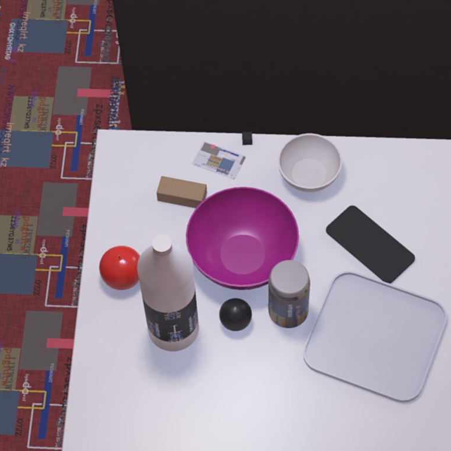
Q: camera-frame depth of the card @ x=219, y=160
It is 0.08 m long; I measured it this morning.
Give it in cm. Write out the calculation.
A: Physical span ≈ 8.0 cm (given)
Edge pixels: (198, 152), (240, 167)
Apparent span = √((240 - 198)² + (167 - 152)²) = 45 px
Focal length ≈ 1390 px
Depth = focal length · physical span / apparent span = 1390 · 8.0 / 45 = 247.1 cm
